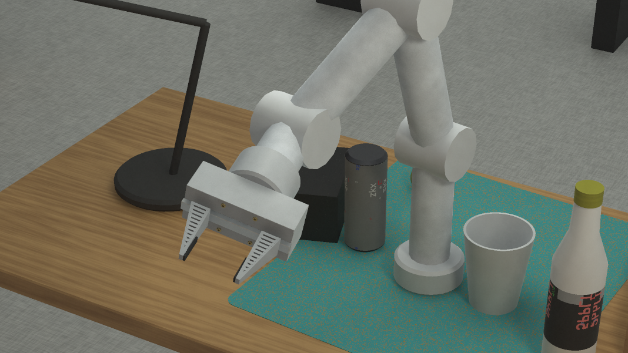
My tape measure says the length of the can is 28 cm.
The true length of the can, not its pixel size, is 28 cm.
